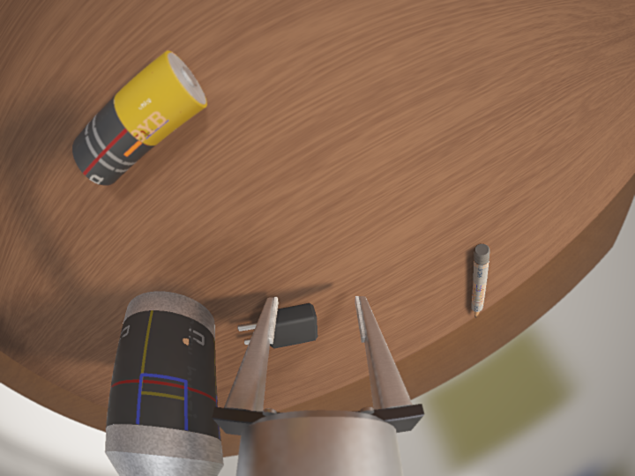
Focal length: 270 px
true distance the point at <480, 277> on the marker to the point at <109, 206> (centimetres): 26.5
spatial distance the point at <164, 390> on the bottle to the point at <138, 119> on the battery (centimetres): 11.6
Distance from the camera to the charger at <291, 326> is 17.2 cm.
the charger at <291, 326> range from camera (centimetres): 17.2
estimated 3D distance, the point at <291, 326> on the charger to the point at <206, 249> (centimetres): 7.5
